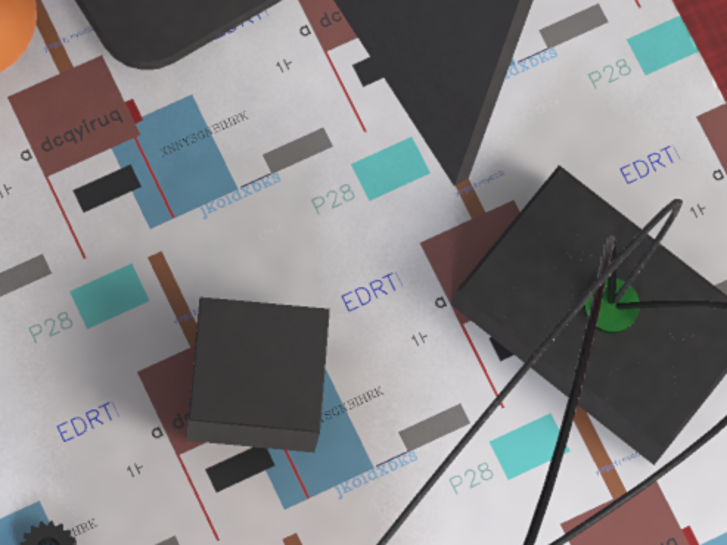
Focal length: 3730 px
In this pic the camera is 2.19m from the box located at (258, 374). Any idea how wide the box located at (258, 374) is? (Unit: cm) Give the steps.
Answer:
Distance ≈ 219.0 cm (from the question)
Opposite edges: (194, 369), (323, 380)
Apparent span = √((323 − 194)² + (380 − 369)²) = 129 px
True span = distance × apparent span ÷ focal length = 219.0 × 129 ÷ 3730 = 7.6 cm
